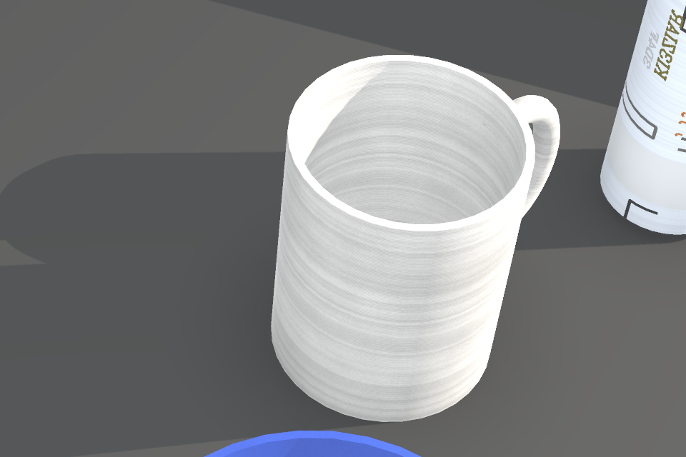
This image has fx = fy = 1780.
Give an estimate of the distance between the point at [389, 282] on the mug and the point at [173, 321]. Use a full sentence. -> The 3D distance between the point at [389, 282] on the mug and the point at [173, 321] comes to 113 mm.
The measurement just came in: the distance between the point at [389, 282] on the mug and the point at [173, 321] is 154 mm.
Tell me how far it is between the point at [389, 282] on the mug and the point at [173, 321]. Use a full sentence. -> Measured in 3D, the distance from the point at [389, 282] on the mug to the point at [173, 321] is 154 mm.
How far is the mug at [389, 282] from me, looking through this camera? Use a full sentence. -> Relative to the camera, the mug at [389, 282] sits at a depth of 795 mm.
